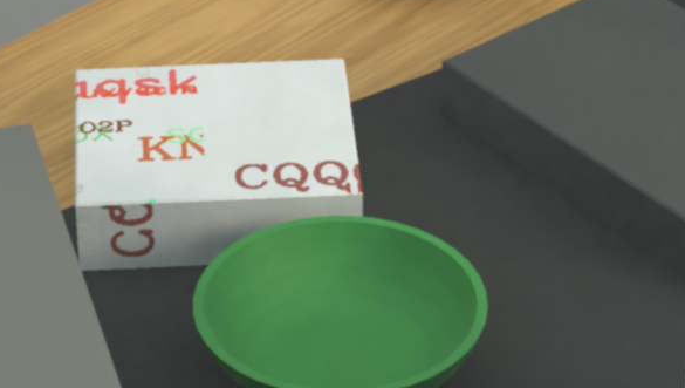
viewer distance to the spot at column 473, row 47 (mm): 989
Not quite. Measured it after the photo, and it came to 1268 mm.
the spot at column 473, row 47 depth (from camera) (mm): 1268
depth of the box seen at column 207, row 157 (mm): 1191
